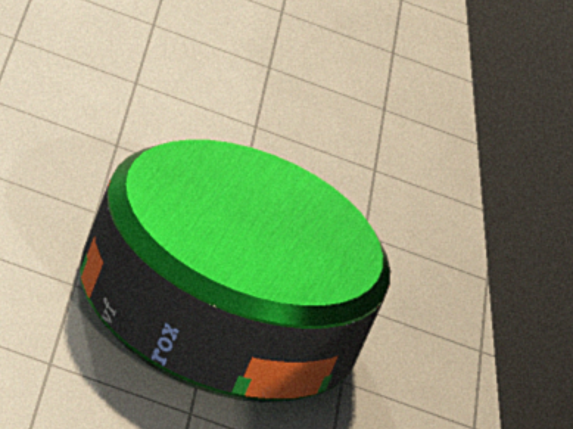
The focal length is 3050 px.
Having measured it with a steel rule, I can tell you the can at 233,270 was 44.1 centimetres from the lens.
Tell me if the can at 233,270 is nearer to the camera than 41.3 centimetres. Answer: Nope.
